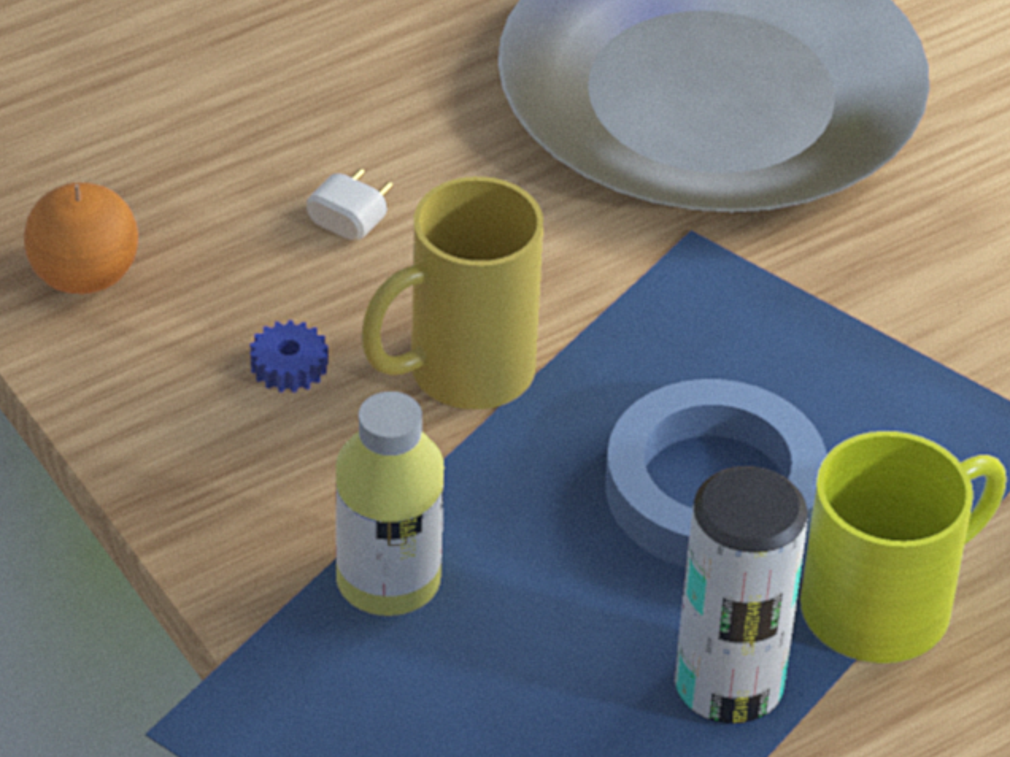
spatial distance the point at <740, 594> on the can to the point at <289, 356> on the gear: 0.33 meters
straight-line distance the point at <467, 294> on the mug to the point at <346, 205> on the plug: 0.16 meters
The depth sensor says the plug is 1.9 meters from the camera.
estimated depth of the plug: 1.9 meters
